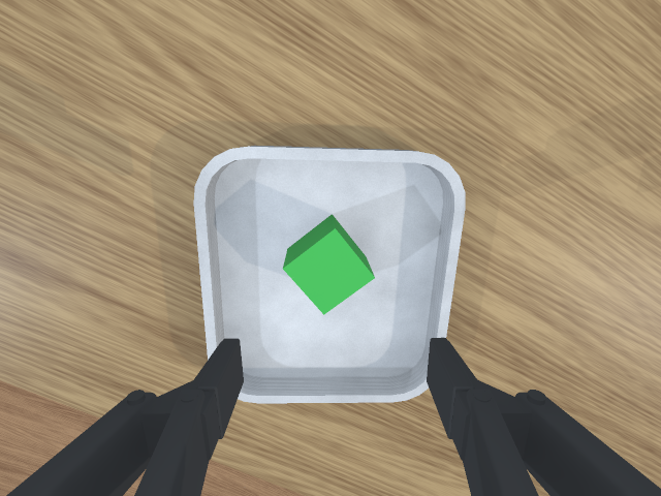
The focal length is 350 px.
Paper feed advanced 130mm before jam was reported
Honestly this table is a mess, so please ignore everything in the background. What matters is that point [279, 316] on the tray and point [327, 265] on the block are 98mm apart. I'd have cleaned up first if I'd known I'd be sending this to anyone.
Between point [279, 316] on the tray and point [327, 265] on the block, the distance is 98mm.
